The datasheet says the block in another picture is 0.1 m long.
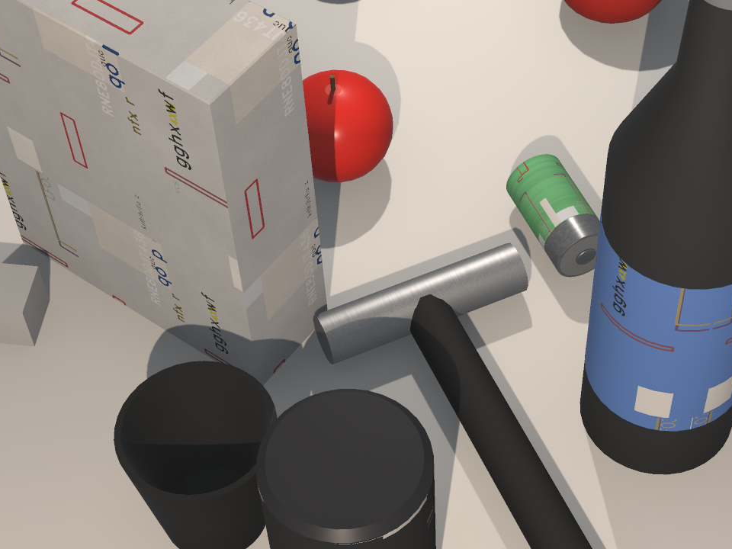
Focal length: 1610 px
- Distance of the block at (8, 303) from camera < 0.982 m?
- yes
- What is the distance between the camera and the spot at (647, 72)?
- Roughly 0.941 m.
